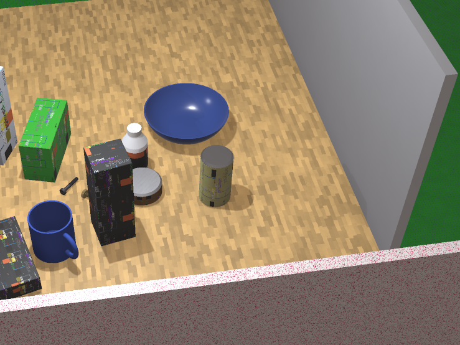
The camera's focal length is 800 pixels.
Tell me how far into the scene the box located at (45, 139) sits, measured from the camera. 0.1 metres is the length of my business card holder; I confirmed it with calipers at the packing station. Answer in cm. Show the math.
Real size ≈ 18.4 cm
Edge pixels: (31, 179), (58, 100)
Apparent size = √((58 − 31)² + (179 − 100)²) = 83 px
Distance from the camera = focal length × real size ÷ apparent size = 800 × 18.4 ÷ 83 = 177.3 cm
